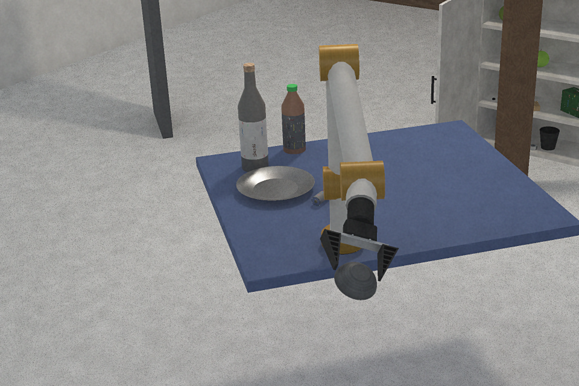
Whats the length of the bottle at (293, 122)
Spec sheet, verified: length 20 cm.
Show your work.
Physical size ≈ 20.0 cm (as stated)
There's nothing to calculate: the length is 20.0 cm.
